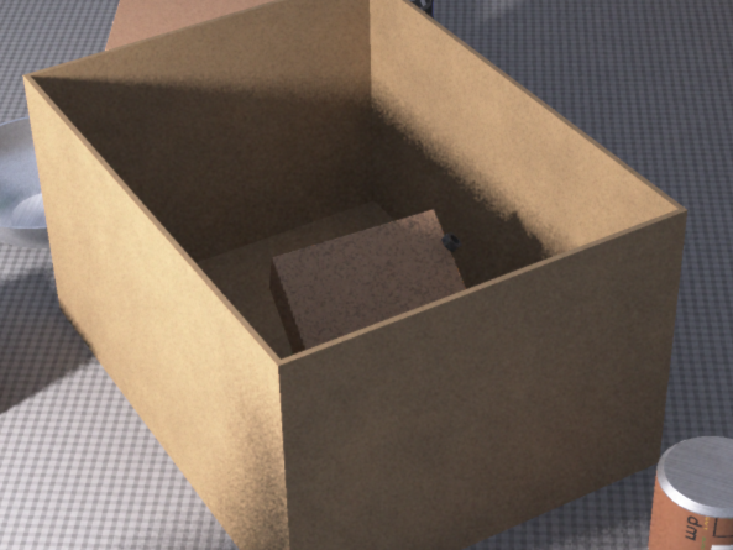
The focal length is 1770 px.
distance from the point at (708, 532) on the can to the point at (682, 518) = 2 centimetres
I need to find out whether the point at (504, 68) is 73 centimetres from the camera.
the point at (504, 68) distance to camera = 174 centimetres
